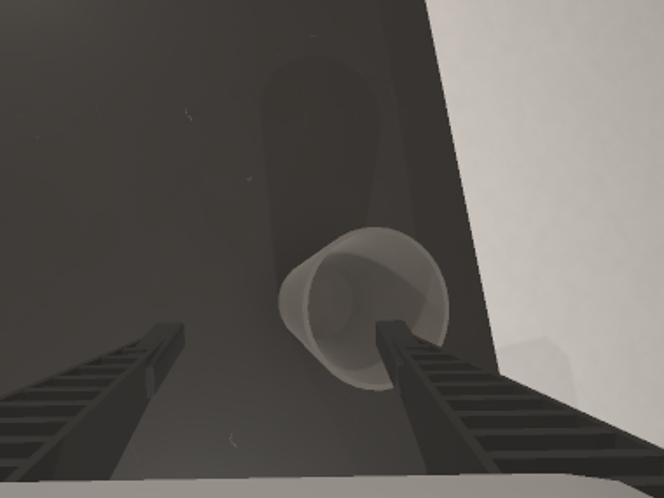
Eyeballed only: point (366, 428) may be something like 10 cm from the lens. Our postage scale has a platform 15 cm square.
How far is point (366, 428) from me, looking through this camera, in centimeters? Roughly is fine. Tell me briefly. Approximately 38 cm.
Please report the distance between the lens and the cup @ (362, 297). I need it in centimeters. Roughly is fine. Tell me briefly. Roughly 37 cm from the viewpoint.
